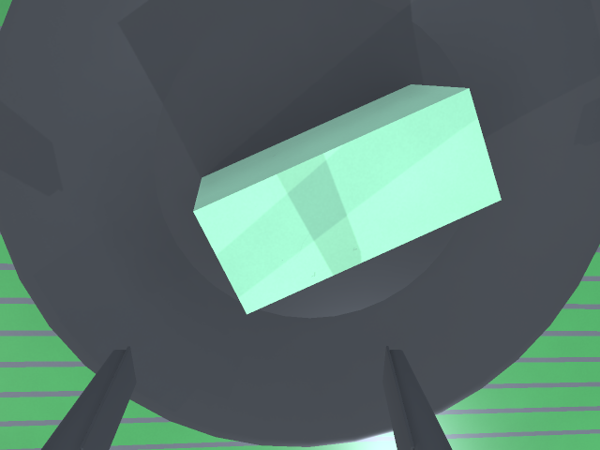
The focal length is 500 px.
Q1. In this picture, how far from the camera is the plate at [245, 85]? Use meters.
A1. 0.167

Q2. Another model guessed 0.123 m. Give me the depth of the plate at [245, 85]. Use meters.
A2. 0.167

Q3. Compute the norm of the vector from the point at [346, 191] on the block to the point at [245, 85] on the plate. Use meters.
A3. 0.058

